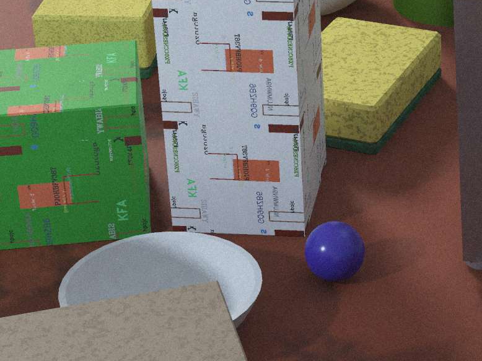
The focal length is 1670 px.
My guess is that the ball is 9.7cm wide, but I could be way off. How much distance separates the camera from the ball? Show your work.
Physical span ~ 2.7 cm
Edge pixels: (305, 251), (364, 251)
Span in the image = 364 - 305 = 59 px
Depth = focal length * physical span / span in the image = 1670 * 2.7 / 59 = 76.4 cm
